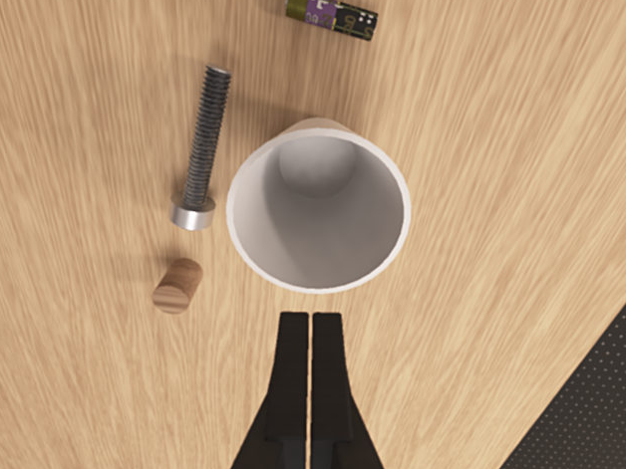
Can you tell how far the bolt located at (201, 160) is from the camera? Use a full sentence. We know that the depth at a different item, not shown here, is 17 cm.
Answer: Along the camera's viewing axis, the bolt located at (201, 160) is 21.6 cm out.
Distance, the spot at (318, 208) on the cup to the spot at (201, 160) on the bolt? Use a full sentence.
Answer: A straight line from the spot at (318, 208) on the cup to the spot at (201, 160) on the bolt would be 8.3 cm long.
